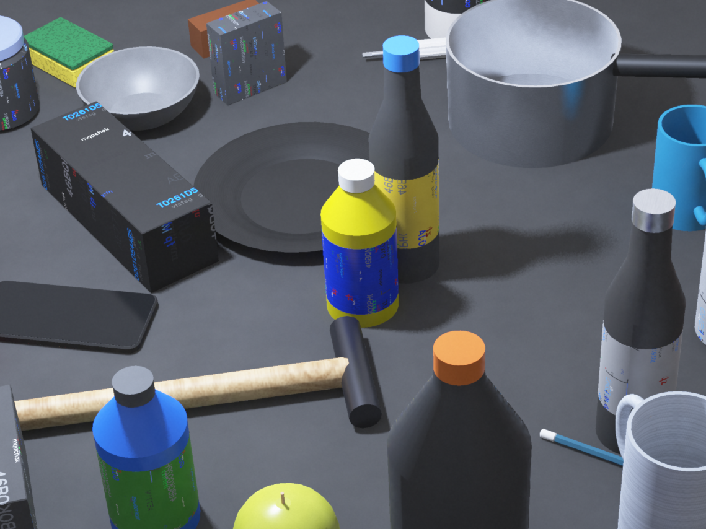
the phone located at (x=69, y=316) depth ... 1.5m
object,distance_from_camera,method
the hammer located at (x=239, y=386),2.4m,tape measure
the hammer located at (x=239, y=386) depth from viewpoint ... 2.4m
